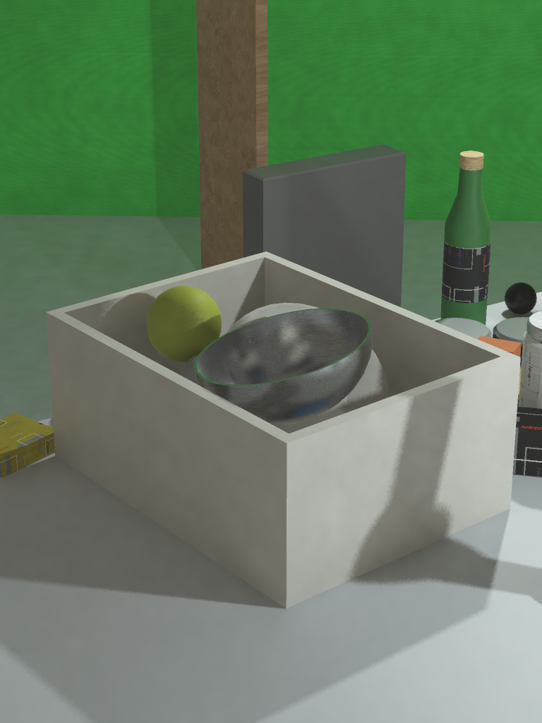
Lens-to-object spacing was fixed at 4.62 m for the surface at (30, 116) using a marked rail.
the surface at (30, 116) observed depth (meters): 4.62
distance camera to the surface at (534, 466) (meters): 1.58
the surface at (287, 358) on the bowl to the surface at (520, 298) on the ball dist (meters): 0.54
